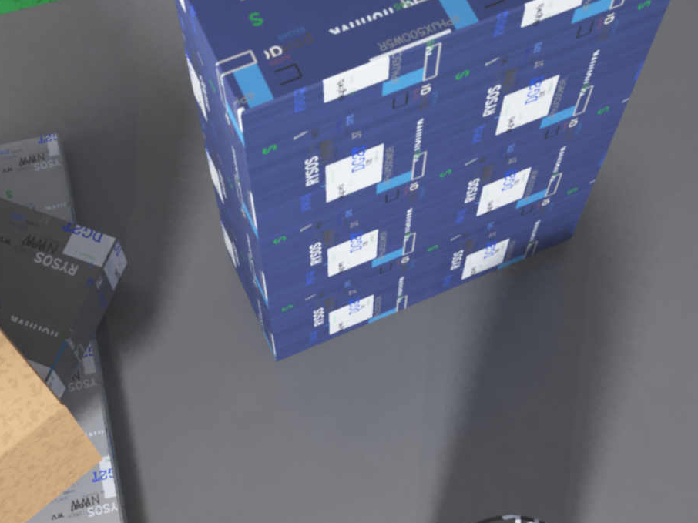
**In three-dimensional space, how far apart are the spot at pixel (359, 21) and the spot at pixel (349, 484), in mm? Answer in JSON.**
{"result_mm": 246}

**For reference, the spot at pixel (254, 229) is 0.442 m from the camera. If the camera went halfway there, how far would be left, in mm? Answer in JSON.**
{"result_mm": 221}

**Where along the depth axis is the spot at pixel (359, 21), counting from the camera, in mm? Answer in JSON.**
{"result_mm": 375}

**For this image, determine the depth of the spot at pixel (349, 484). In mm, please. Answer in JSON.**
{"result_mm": 546}

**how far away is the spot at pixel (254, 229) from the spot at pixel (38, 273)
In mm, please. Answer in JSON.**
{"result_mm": 145}

